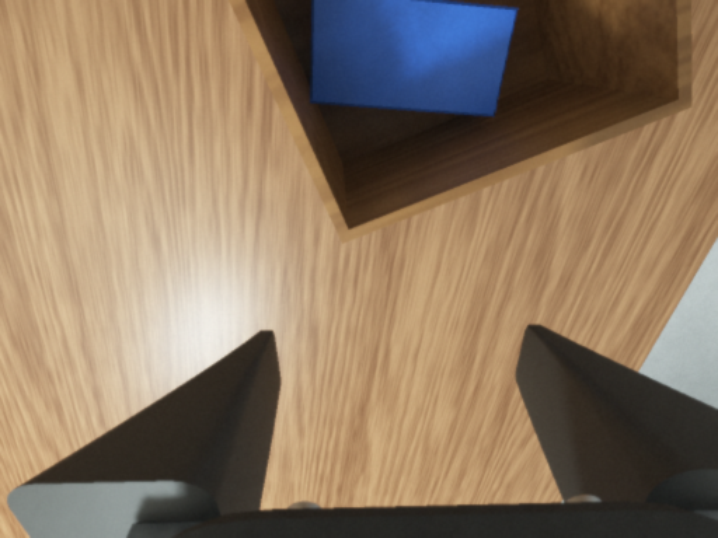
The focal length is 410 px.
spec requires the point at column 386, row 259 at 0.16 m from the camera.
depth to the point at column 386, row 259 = 0.227 m
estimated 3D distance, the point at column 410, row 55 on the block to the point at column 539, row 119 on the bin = 0.05 m
